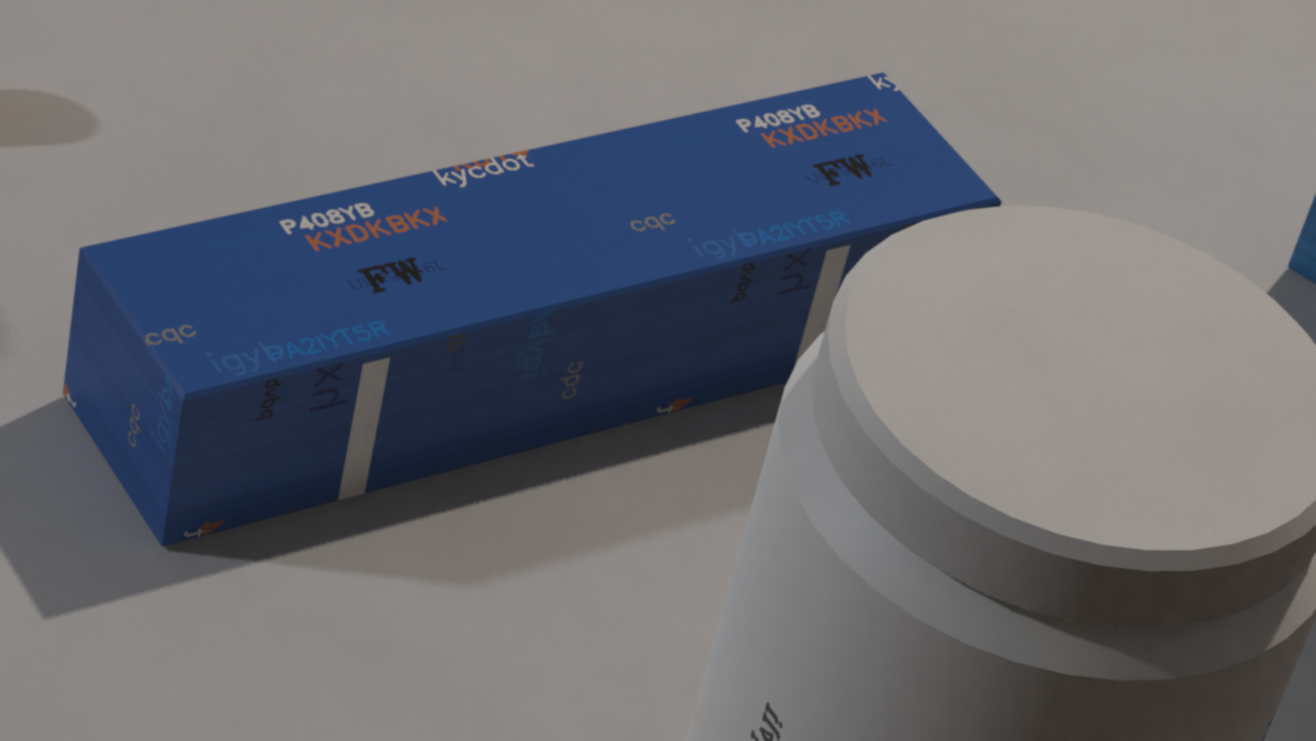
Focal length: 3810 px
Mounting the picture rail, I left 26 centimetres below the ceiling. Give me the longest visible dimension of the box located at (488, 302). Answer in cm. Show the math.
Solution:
Depth ~ 73.8 cm
Edges: (73, 409), (983, 181)
Apparent size = sqrt((983 - 73)**2 + (409 - 181)**2) = 938 px
Actual size = depth * apparent size / focal length = 73.8 * 938 / 3810 = 18.2 cm
